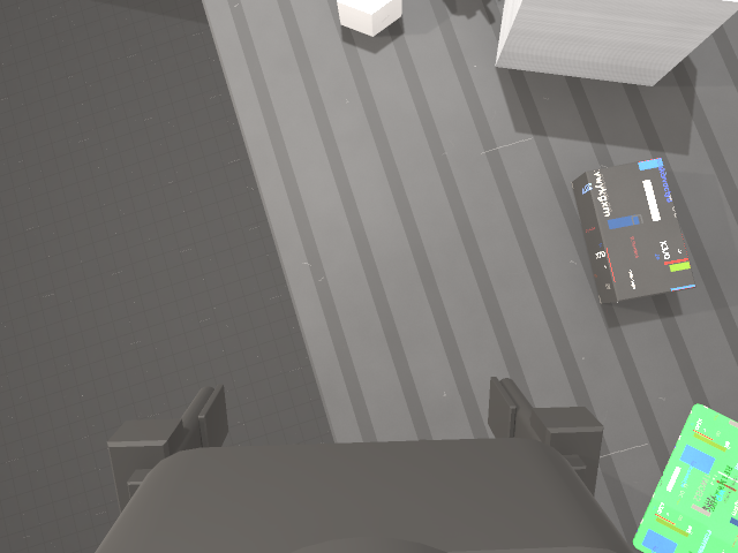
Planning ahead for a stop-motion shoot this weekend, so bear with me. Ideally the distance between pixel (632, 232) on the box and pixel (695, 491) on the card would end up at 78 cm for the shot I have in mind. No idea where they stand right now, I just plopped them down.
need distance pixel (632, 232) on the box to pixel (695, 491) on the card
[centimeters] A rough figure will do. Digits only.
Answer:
15
